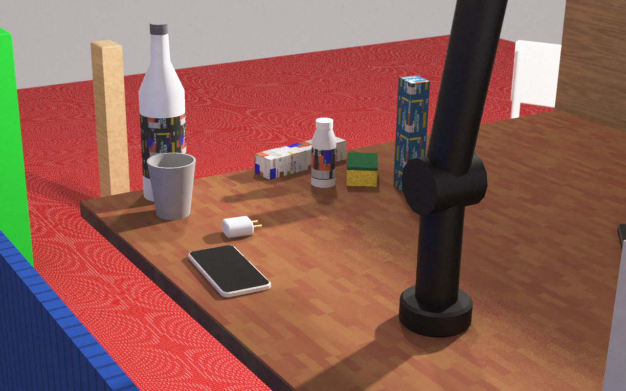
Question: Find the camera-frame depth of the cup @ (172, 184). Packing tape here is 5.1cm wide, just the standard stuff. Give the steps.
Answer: Real span: about 11.5 cm
Opposite edges: (171, 152), (171, 219)
Span in the image = 219 - 152 = 67 px
Focal length: about 970 px
Distance = focal length * real span / span in the image = 970 * 11.5 / 67 = 166.5 cm
